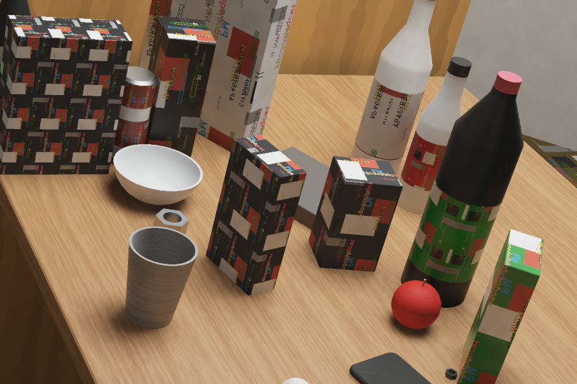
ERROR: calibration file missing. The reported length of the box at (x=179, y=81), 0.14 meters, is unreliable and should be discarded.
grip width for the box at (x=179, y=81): 0.07 meters
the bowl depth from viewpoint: 1.71 meters
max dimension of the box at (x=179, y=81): 0.18 meters
